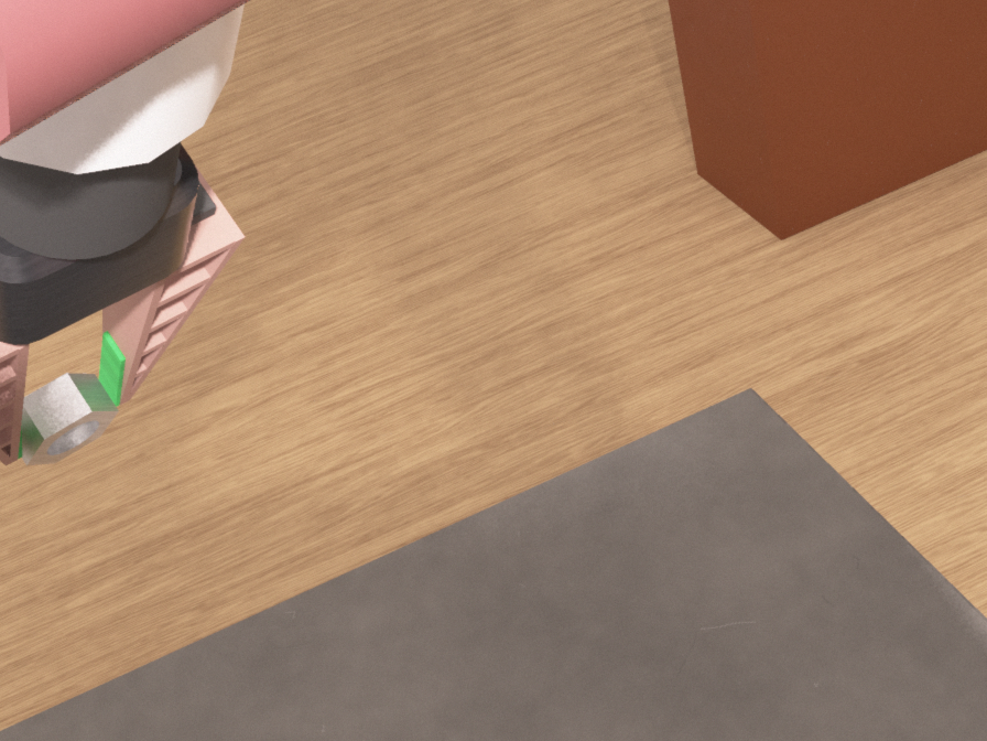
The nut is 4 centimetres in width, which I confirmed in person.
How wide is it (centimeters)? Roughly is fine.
4 centimetres
